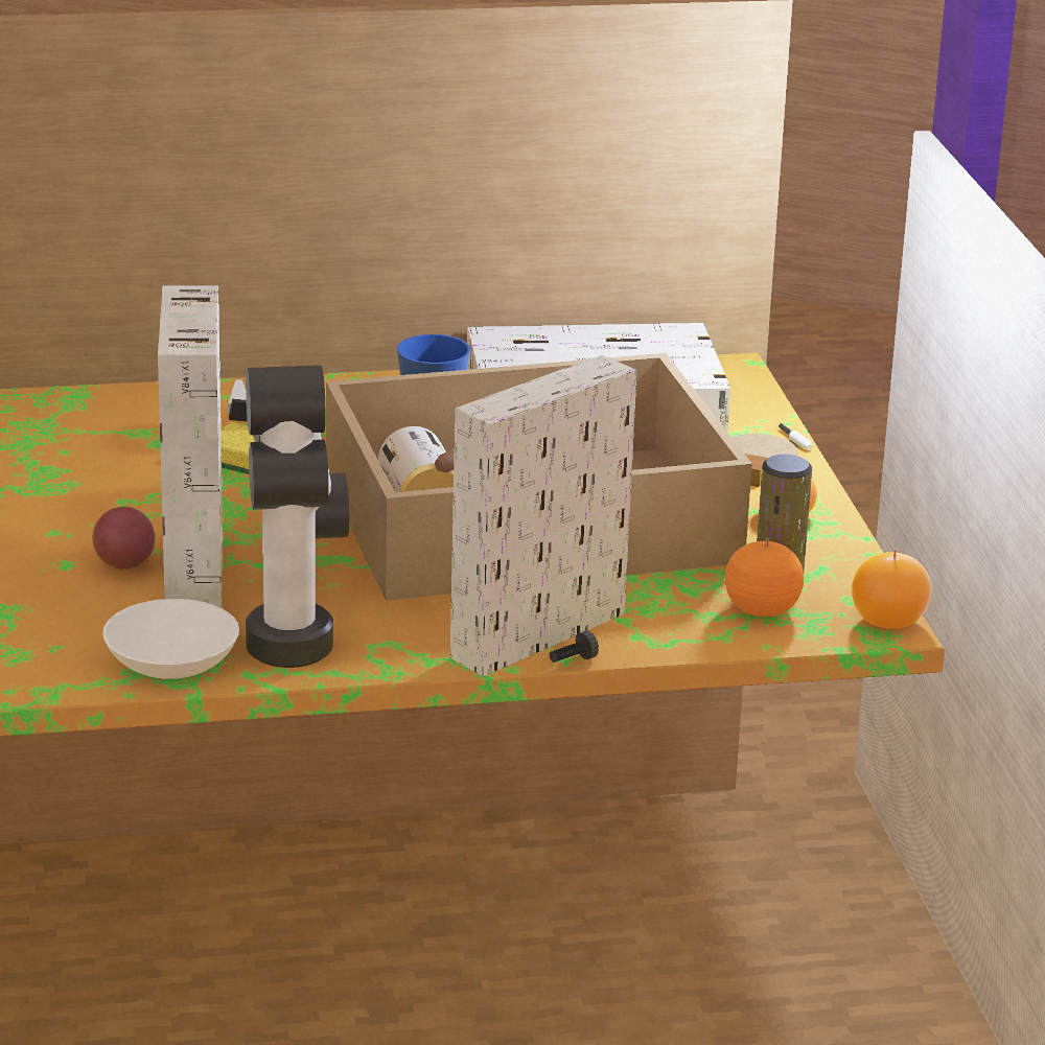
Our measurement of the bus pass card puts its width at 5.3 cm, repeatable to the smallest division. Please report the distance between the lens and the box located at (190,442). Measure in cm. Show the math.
Actual size ≈ 6.1 cm
Opposite edges: (160, 447), (221, 446)
Size in pixels = sqrt((221 - 160)^2 + (447 - 446)^2) = 61 px
Focal length ≈ 2980 px
Distance = focal length * actual size / size in pixels = 2980 * 6.1 / 61 = 298.0 cm
